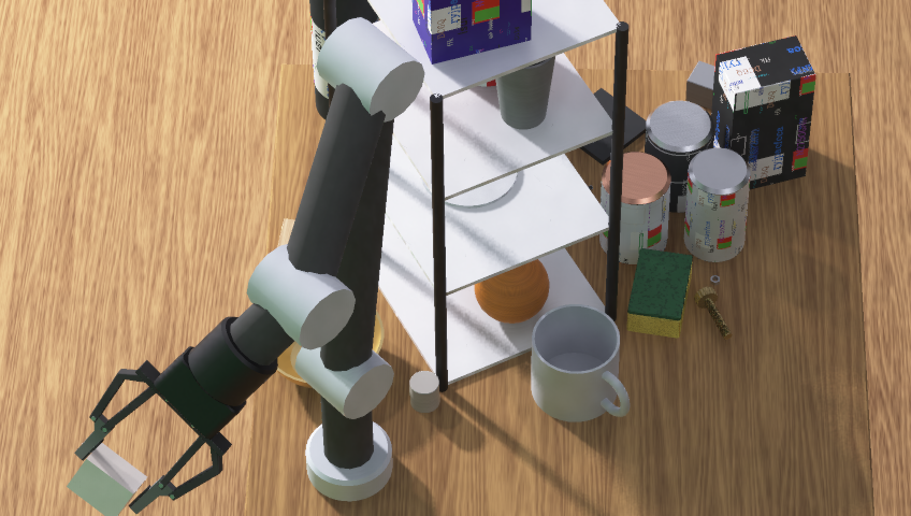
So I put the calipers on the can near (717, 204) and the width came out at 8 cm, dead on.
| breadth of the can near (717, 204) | 8 cm. |
